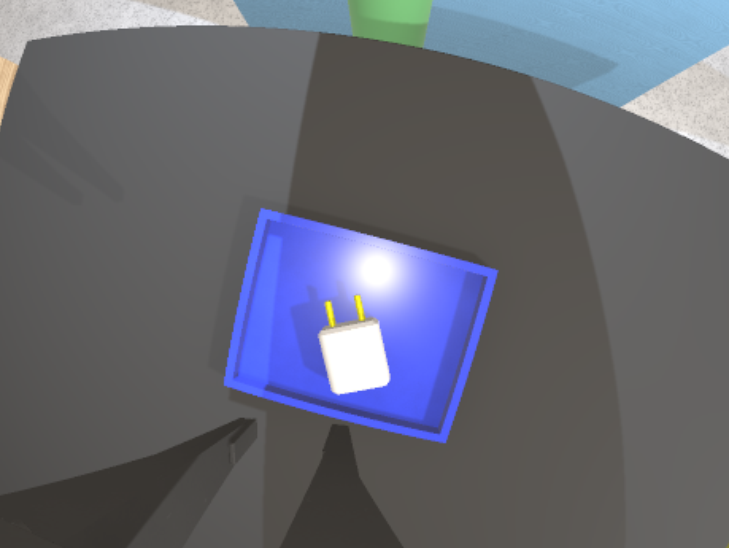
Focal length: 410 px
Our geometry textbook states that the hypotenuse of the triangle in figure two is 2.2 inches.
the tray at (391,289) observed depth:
10.6 inches
